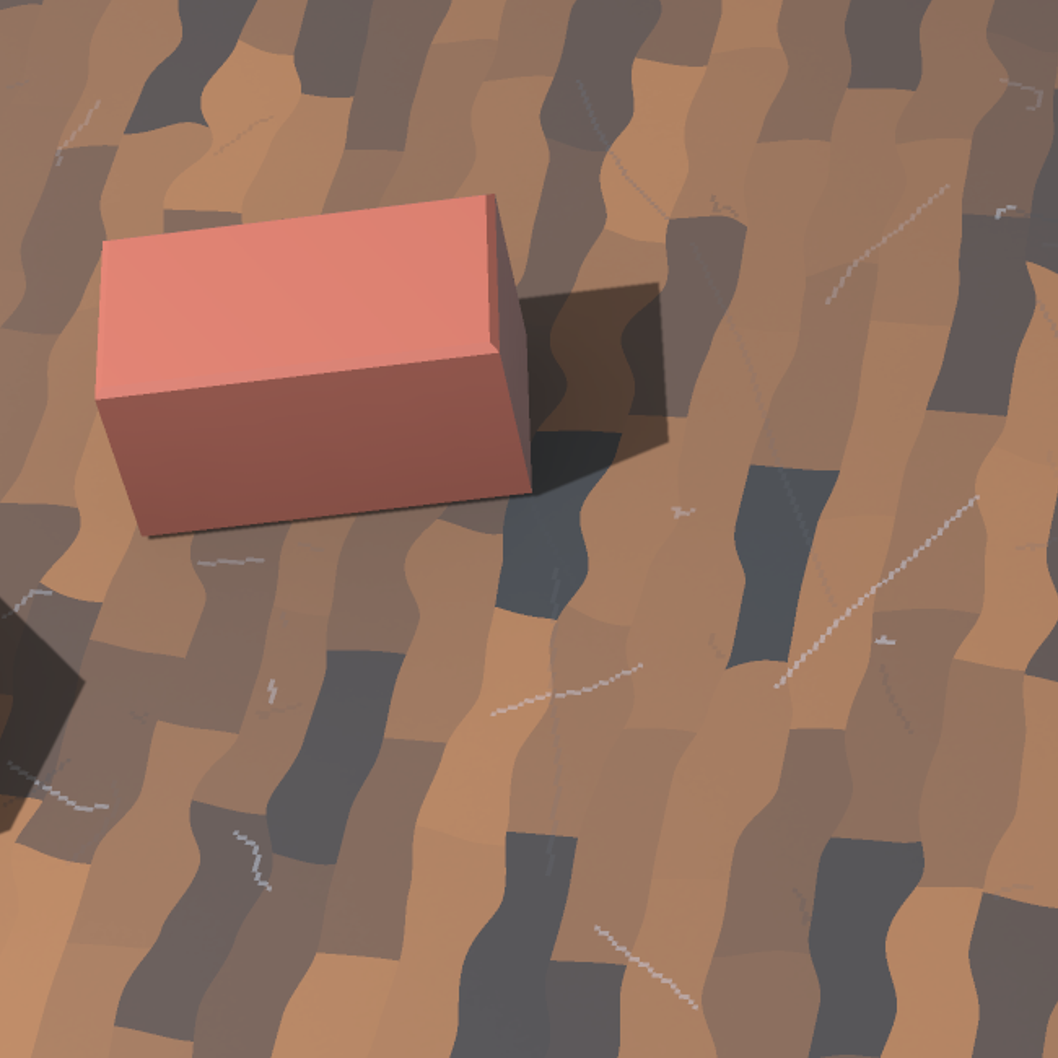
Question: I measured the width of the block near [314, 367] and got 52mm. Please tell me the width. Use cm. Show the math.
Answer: Actual span = 5.2 cm (from the question)
No estimate is needed, so the answer is 5.2 cm.
